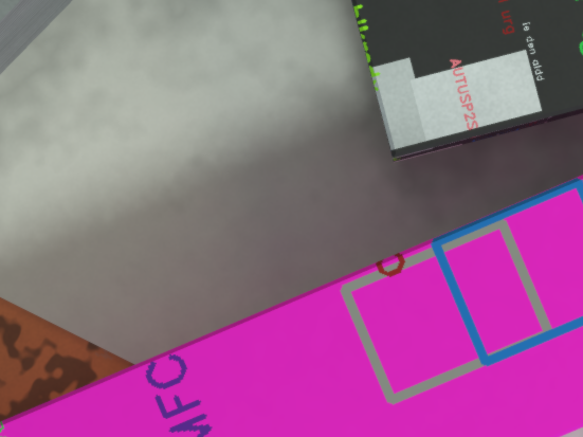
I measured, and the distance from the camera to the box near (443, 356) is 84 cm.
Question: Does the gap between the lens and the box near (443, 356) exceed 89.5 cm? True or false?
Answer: false

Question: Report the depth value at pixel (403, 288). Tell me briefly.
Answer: Depth: 84 cm.

